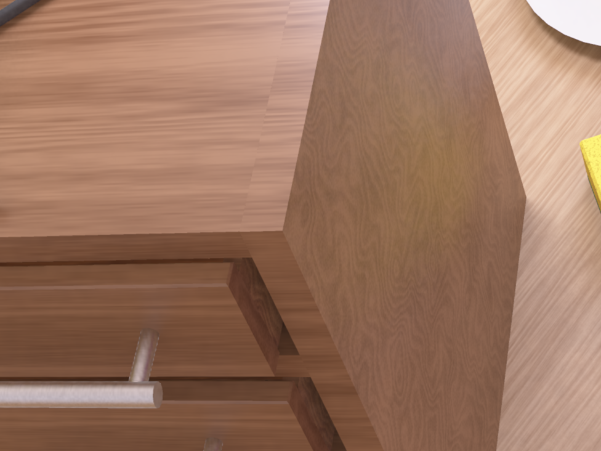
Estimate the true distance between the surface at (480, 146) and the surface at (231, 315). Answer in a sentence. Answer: It comes to 34.1 cm.
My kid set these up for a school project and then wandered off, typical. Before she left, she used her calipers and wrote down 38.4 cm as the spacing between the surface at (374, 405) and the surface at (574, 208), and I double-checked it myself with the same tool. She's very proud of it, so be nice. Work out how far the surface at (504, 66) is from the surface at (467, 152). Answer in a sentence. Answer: I get 24.6 cm.
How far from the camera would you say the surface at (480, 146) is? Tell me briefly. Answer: 115.7 cm from the camera.
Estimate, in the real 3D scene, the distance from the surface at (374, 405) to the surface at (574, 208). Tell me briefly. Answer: 38.4 cm
